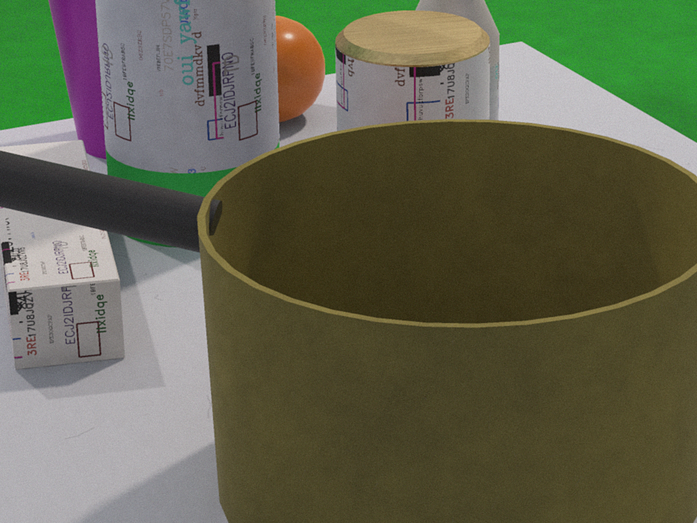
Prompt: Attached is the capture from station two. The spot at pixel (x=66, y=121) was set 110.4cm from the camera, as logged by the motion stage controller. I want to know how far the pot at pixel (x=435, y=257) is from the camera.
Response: The depth is 82.9cm.

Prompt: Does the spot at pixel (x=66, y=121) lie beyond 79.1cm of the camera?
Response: Yes

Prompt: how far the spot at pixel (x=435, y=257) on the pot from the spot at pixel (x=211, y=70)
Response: Straight line: 15.5cm.

